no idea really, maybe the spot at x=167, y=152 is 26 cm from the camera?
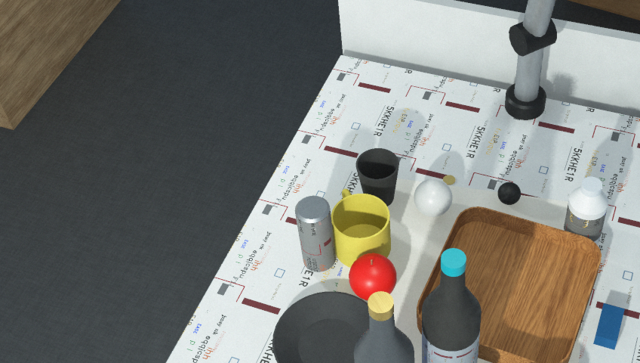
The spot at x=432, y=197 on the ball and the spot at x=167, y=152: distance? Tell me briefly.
Close to 128 cm.
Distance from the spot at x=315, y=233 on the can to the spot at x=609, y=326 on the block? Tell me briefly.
approx 45 cm
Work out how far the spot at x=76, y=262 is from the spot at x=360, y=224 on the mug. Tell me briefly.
Straight line: 110 cm.
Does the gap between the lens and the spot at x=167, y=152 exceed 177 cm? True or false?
True.
